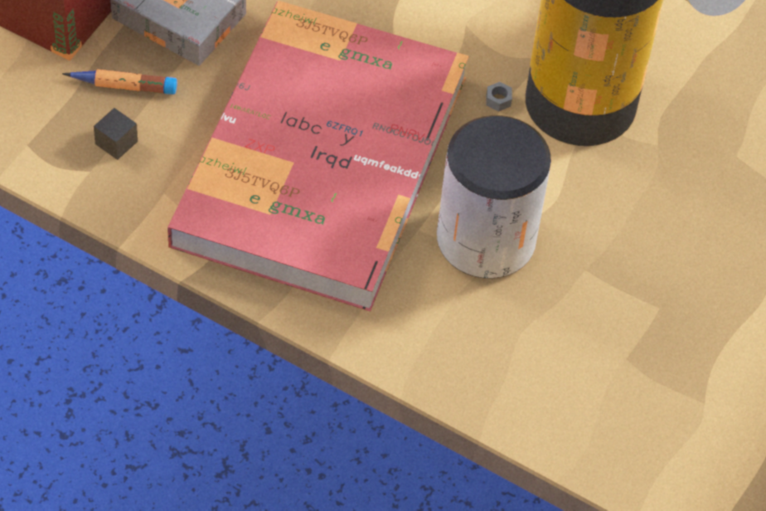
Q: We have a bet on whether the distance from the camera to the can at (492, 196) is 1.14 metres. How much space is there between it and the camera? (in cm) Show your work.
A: Physical size ~ 12.5 cm
Edges: (481, 277), (504, 116)
Size in the image = sqrt((504 - 481)**2 + (277 - 116)**2) = 163 px
Focal length ~ 2210 px
Depth = focal length * physical size / size in the image = 2210 * 12.5 / 163 = 169.5 cm
